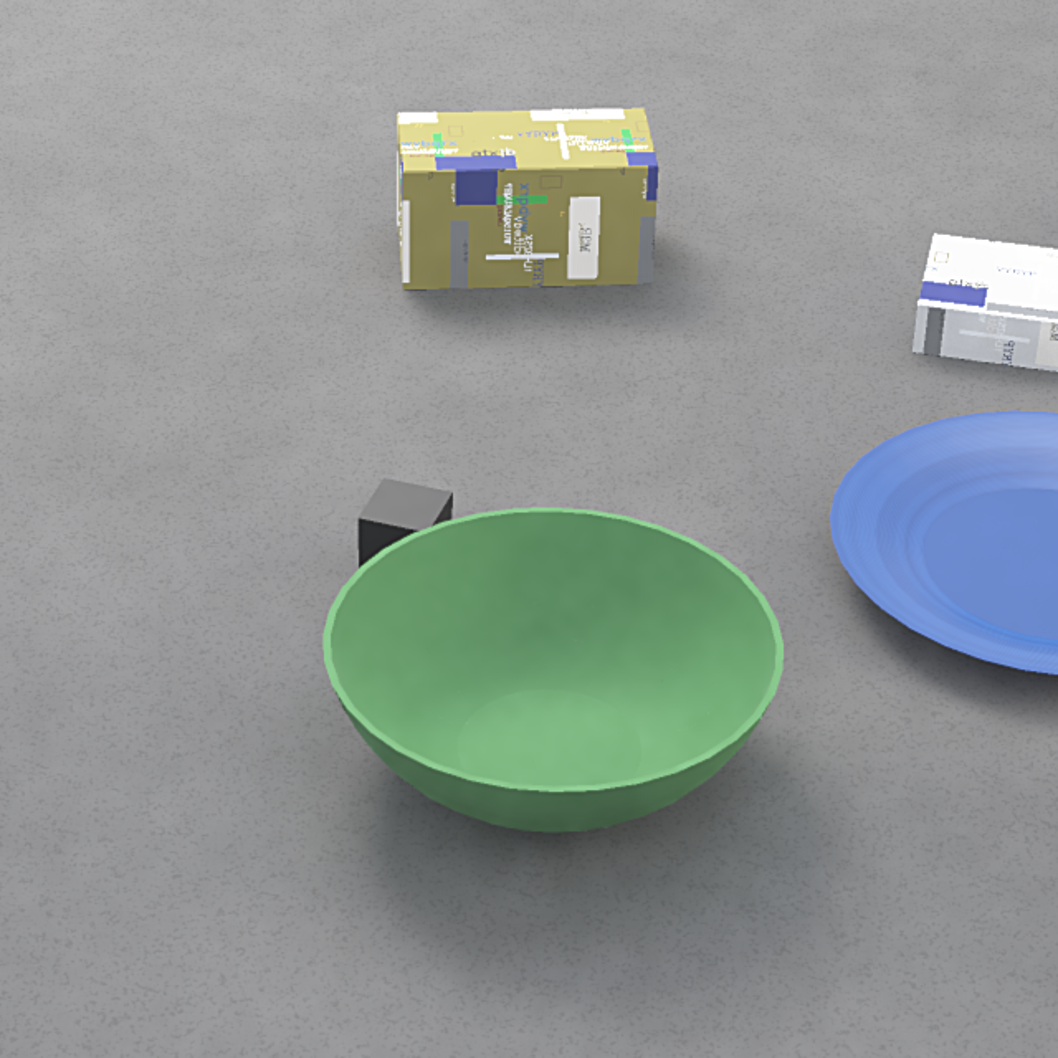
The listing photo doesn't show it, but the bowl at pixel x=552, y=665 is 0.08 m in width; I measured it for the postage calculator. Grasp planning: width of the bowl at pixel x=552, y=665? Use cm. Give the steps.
Actual span ≈ 8.0 cm (given)
There's nothing to calculate: the width is 8.0 cm.
